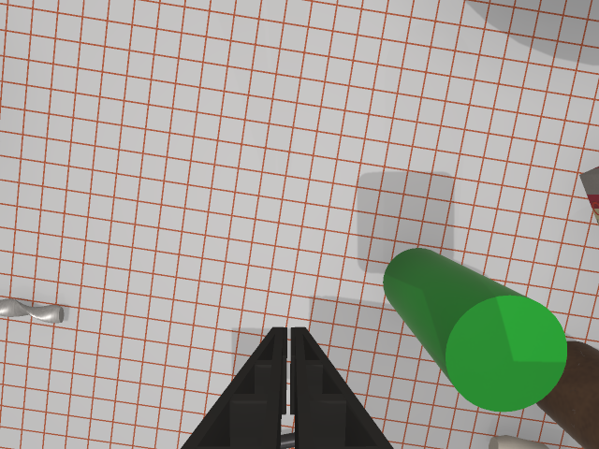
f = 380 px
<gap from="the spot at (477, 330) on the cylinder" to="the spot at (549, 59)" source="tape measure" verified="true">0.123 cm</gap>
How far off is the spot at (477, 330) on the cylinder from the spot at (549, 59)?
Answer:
It looks closer to 0.123 meters, so I'd double-check that 0.123 cm.
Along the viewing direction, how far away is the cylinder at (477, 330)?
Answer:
0.09 meters
